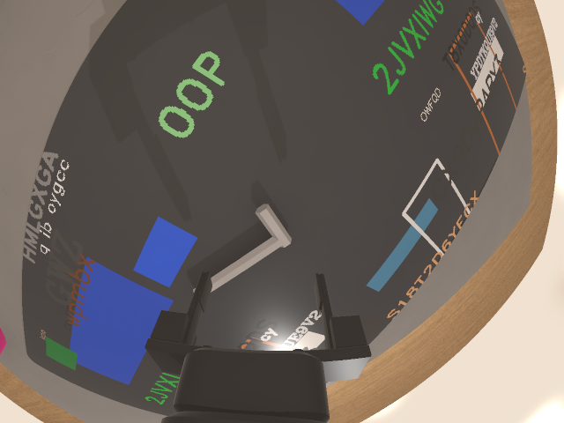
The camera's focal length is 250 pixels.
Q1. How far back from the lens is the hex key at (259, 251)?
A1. Approximately 159 mm.

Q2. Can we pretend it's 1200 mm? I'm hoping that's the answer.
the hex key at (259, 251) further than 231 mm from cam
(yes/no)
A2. No.

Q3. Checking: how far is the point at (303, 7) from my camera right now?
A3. Approximately 117 mm.

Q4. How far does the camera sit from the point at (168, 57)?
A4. Approximately 110 mm.

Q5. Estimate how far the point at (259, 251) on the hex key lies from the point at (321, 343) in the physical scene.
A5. Approximately 138 mm.

